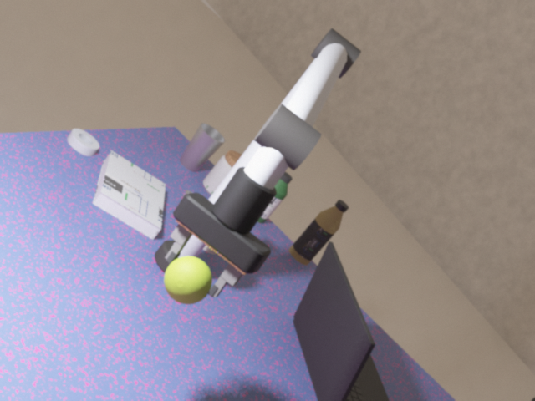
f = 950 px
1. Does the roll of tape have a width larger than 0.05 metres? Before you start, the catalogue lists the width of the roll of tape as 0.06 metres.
yep
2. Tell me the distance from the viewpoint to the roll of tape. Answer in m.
1.87 metres
